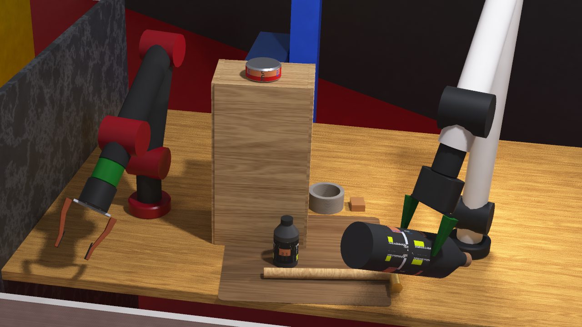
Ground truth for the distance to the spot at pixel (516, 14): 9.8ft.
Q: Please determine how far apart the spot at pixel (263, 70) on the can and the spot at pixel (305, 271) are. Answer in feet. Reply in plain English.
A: It comes to 2.2ft.
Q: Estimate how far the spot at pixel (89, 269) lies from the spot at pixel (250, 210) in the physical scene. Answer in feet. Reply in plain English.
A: I get 1.9ft.
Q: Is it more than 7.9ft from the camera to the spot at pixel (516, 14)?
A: Yes
